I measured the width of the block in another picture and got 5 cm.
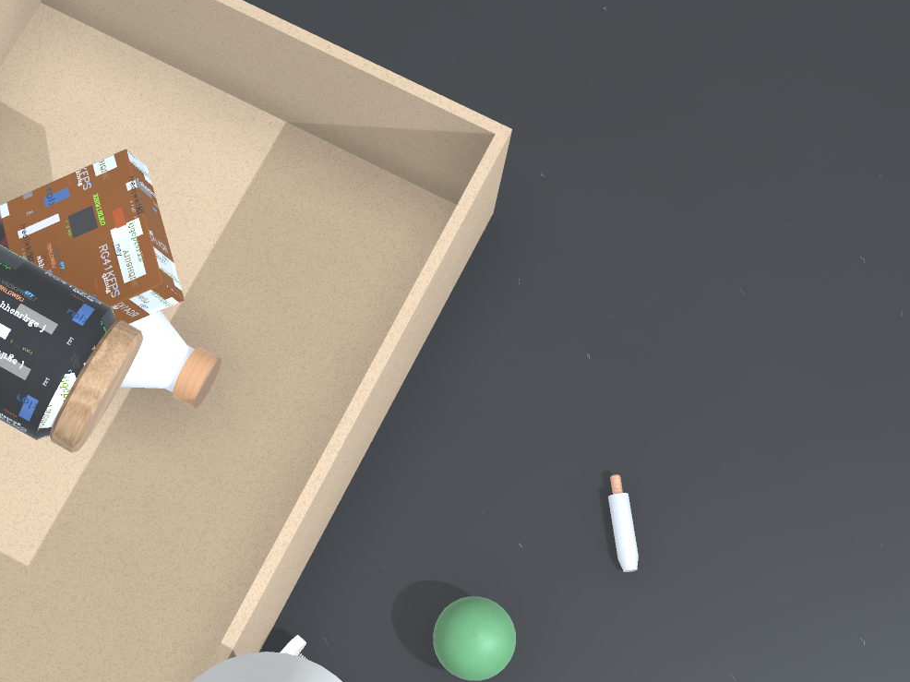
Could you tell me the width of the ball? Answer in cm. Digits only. 4.2
